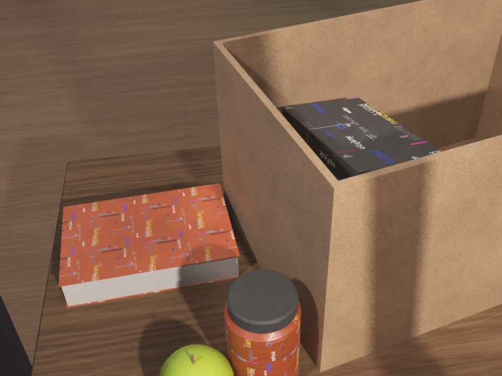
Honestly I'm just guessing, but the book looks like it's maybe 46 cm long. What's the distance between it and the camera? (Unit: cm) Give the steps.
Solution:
Actual size ≈ 18.5 cm
Endpoints: (60, 258), (231, 228)
Size in the image = √((231 − 60)² + (258 − 228)²) = 174 px
Focal length ≈ 590 px
Distance from the camera = focal length × actual size ÷ size in the image = 590 × 18.5 ÷ 174 = 62.7 cm
